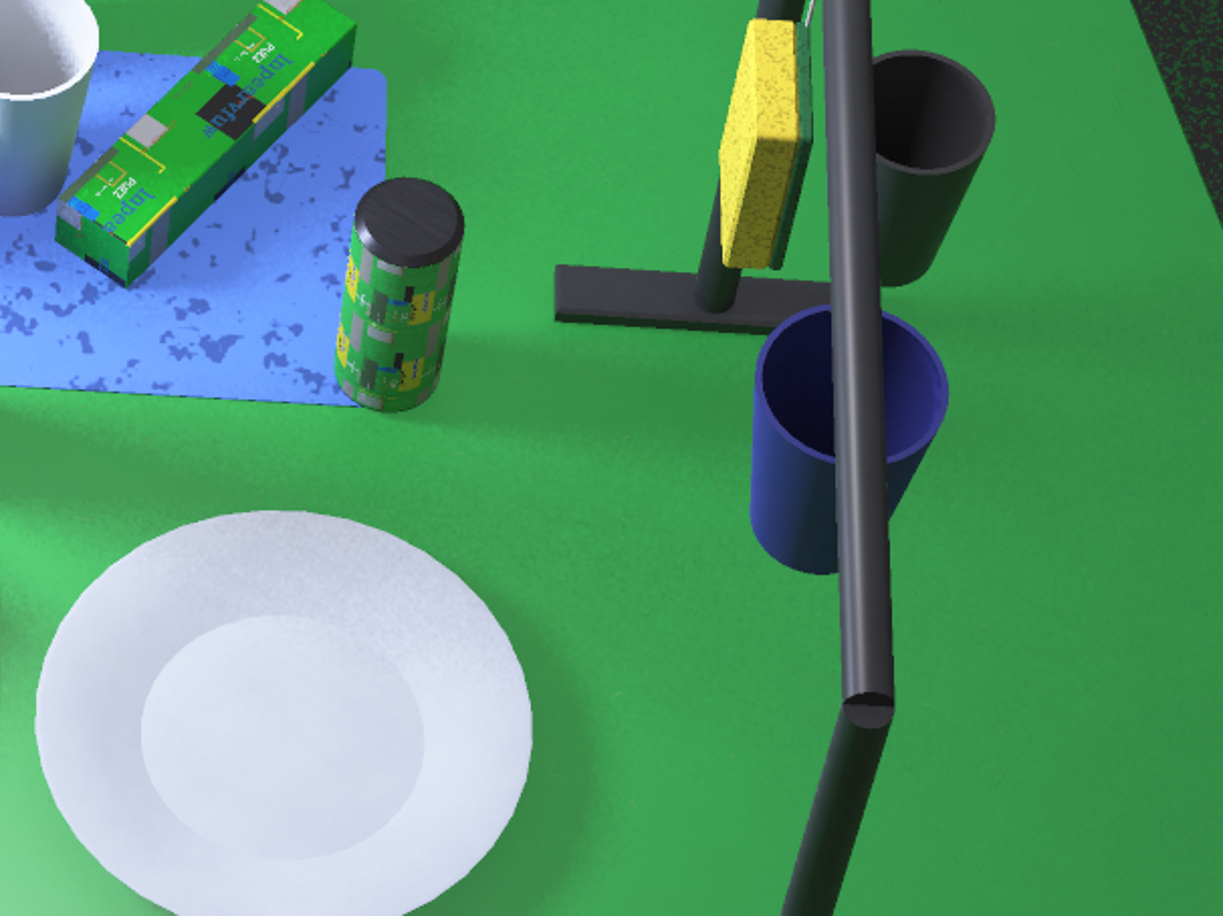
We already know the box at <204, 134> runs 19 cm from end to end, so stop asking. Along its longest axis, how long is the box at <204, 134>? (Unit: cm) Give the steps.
Actual span ≈ 19.0 cm, as given
No estimate is needed, so the answer is 19.0 cm.
